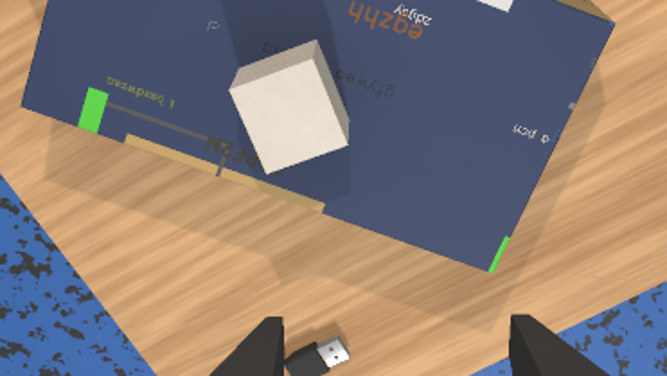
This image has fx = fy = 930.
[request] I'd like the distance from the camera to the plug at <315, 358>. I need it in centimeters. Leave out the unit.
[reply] 45.8
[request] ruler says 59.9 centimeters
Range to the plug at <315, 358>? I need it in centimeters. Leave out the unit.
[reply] 59.9
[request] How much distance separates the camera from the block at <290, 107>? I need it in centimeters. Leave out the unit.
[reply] 43.4
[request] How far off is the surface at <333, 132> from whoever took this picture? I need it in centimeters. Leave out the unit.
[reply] 43.8
